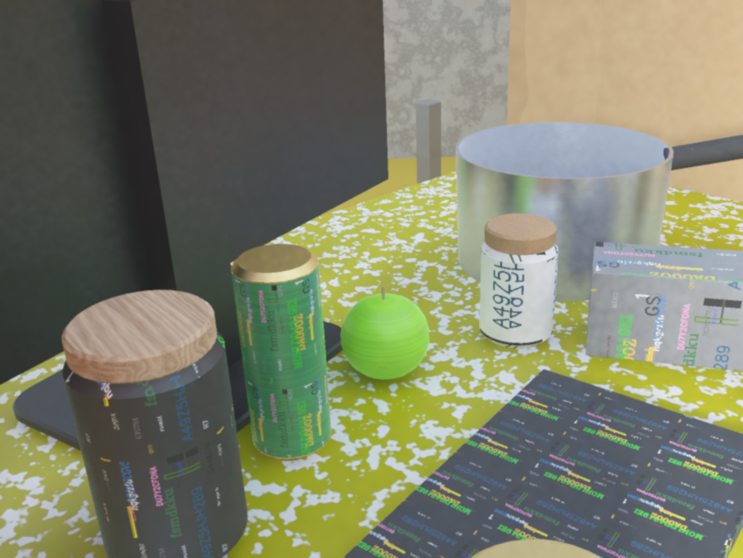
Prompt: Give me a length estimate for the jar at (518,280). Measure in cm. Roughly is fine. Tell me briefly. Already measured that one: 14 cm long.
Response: According to the information above, 14 cm.

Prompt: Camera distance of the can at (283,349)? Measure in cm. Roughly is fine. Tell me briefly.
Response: 61 cm.

